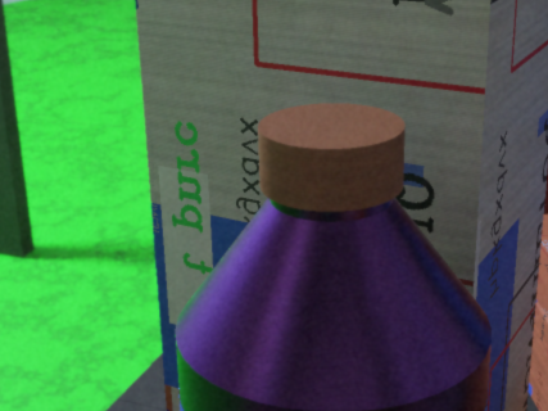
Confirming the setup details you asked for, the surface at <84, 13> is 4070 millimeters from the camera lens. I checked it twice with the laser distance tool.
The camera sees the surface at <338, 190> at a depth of 200 millimeters.
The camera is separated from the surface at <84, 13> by 4070 millimeters.
